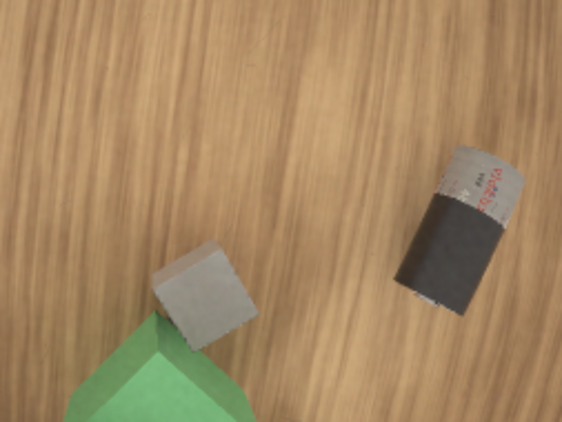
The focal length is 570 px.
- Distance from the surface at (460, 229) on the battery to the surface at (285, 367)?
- Roughly 91 mm.
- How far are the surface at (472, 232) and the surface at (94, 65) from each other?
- Roughly 156 mm.
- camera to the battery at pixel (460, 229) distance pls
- Roughly 210 mm.
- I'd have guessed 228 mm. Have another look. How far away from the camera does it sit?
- Roughly 210 mm.
